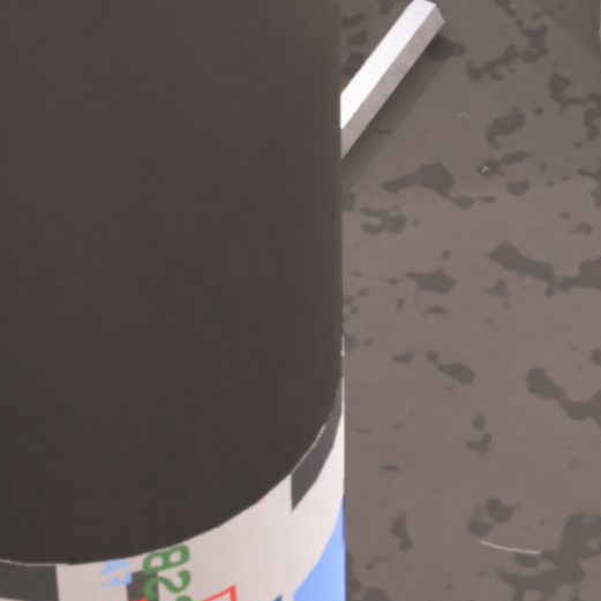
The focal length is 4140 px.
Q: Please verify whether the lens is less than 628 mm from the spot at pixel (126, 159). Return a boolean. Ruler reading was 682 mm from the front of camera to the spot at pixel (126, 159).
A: false
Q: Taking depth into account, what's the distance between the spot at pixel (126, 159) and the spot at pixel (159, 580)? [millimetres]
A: ~107 mm
